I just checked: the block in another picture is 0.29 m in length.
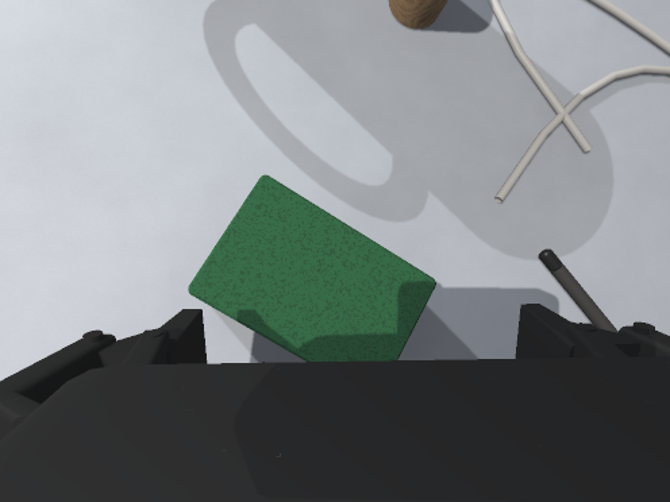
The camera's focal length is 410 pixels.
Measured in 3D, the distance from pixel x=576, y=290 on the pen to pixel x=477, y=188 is 0.077 m.
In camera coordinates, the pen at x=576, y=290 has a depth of 0.225 m.
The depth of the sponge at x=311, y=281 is 0.168 m.
